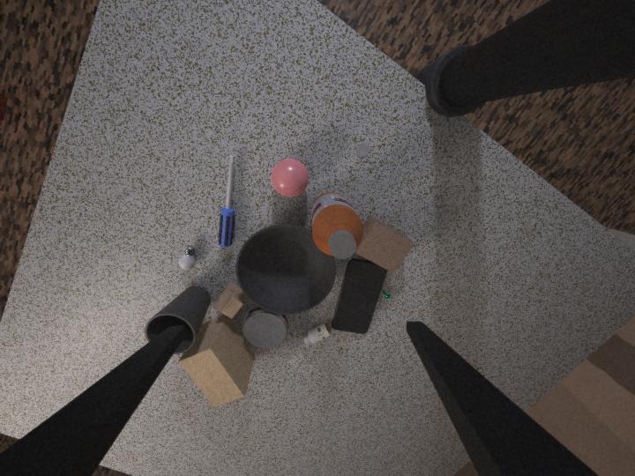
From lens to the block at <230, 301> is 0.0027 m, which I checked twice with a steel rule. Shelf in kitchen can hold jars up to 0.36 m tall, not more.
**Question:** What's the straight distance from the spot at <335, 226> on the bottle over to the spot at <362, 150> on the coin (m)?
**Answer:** around 0.172 m

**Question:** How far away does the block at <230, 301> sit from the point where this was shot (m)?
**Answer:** I think there's been a mix-up: it looks like 0.46 m, not 0.0027 m.

